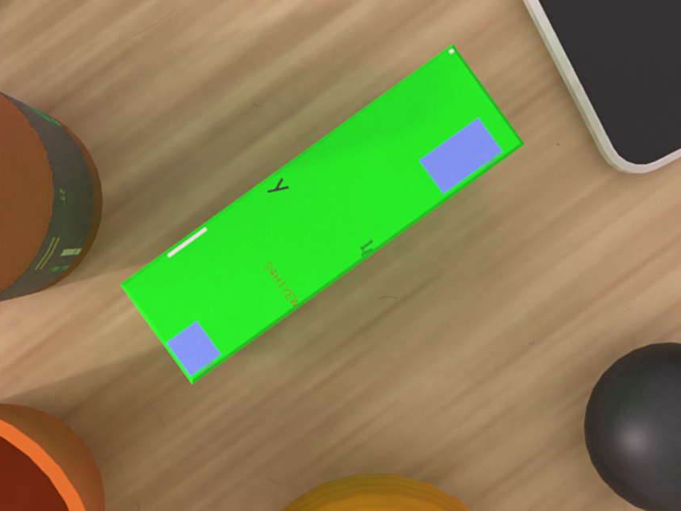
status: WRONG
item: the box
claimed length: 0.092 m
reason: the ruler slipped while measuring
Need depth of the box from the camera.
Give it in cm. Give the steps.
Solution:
Actual size ~ 8.5 cm
Edge pixels: (156, 334), (488, 94)
Apparent size = sqrt((488 - 156)**2 + (334 - 94)**2) = 410 px
Focal length ~ 1330 px
Distance from the camera = focal length * actual size / apparent size = 1330 * 8.5 / 410 = 27.6 cm
